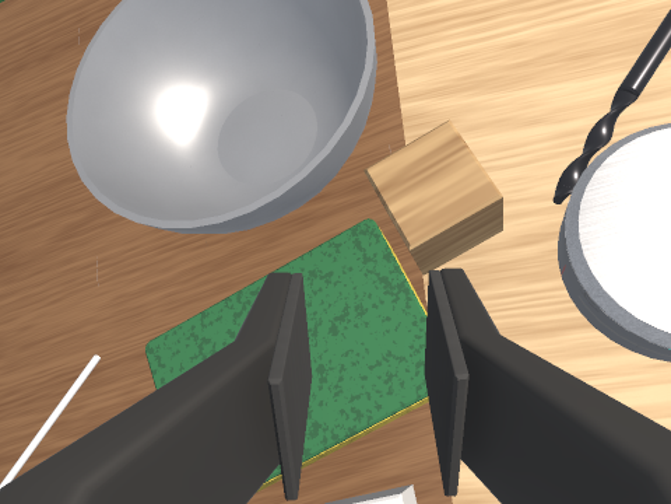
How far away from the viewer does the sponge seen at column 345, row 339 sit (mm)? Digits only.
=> 194
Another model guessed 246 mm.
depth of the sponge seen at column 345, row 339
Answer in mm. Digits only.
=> 194
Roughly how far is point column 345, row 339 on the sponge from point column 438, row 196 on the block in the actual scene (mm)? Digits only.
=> 65
